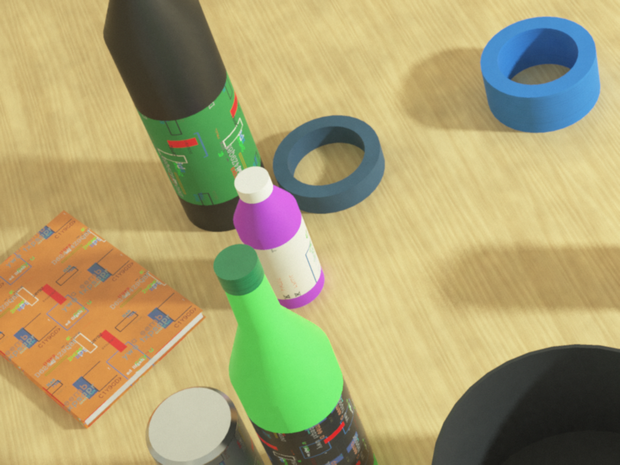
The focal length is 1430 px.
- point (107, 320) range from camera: 1.31 m
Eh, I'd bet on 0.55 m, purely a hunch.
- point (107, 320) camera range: 1.31 m
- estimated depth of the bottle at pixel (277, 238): 1.21 m
